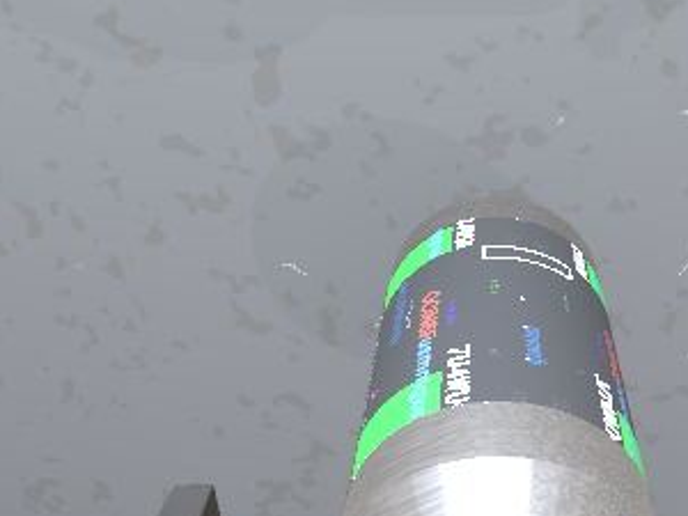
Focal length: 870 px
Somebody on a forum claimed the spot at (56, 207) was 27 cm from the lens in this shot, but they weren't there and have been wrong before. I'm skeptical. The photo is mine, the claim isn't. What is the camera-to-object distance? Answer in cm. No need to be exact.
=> 29
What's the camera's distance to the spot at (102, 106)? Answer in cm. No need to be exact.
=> 27
